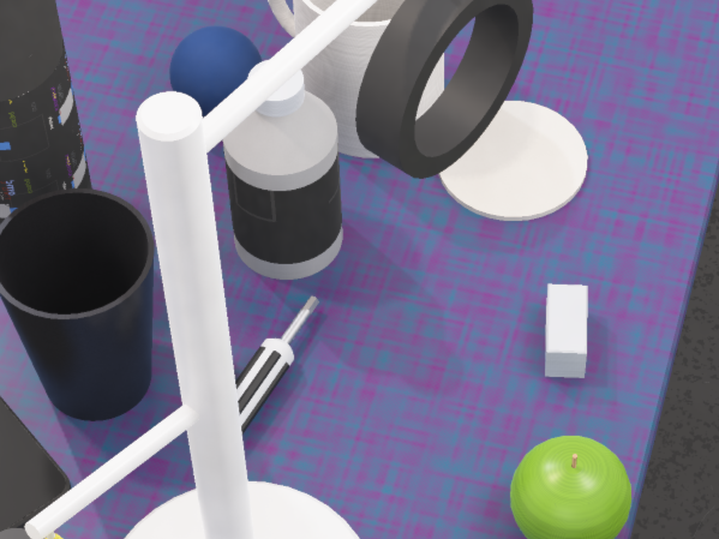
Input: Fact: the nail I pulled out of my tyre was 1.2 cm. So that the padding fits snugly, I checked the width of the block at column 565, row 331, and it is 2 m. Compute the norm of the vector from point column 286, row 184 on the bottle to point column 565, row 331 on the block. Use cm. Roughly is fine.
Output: Around 18 cm
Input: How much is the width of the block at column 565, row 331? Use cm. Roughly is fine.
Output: I think there's been a mix-up: it looks like 2 cm, not 2 m.
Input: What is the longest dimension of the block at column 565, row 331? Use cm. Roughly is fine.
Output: Around 5 cm
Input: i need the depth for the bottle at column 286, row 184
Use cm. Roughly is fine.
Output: Around 122 cm
